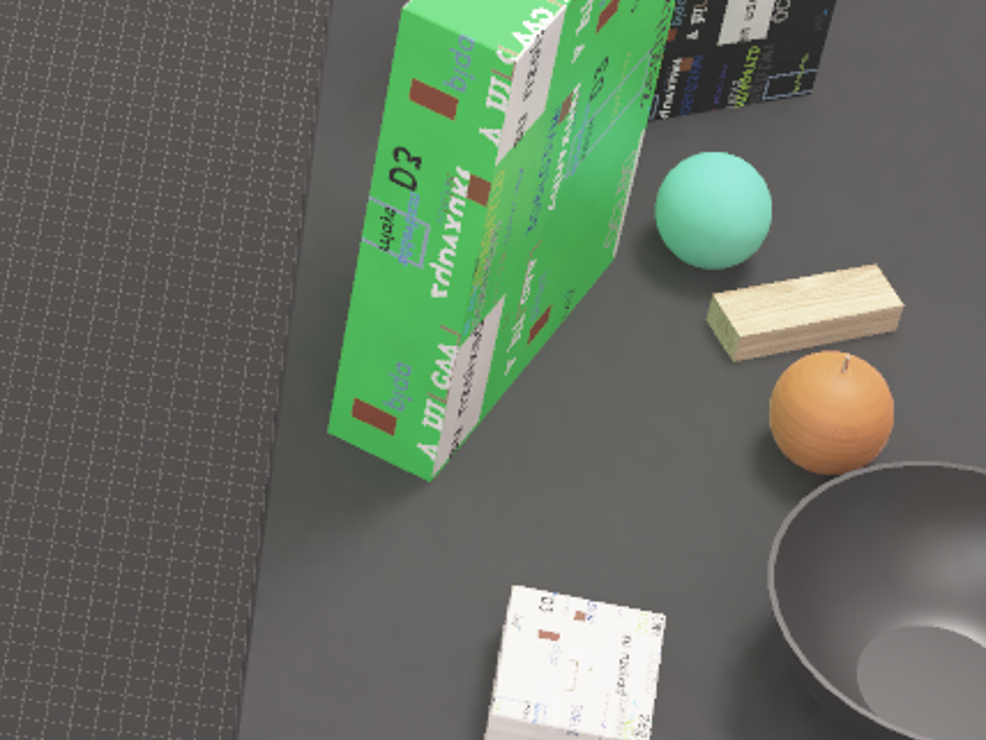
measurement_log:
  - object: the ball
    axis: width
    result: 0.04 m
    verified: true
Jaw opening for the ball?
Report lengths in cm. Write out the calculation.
Physical size = 4.0 cm (from the question)
Answer: 4.0 cm
